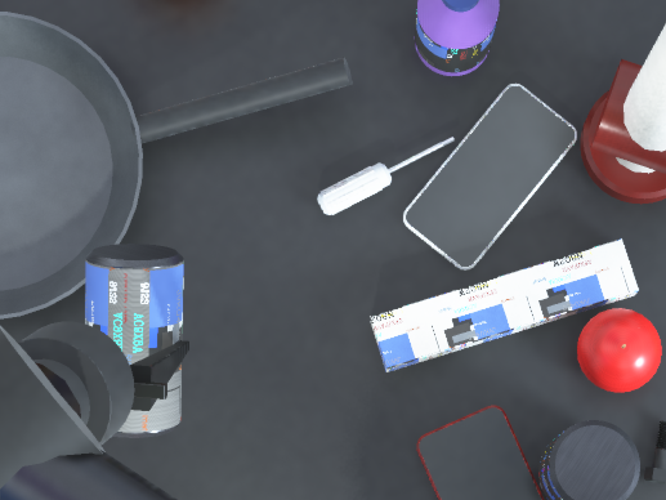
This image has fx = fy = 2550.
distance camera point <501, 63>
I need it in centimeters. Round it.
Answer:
200
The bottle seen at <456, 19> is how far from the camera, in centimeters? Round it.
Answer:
186
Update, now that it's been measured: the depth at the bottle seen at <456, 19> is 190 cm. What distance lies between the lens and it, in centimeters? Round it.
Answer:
190
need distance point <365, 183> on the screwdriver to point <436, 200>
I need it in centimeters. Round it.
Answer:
6
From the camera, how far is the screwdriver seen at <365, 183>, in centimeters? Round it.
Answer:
202
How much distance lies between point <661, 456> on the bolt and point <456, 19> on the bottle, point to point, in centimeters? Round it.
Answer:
38
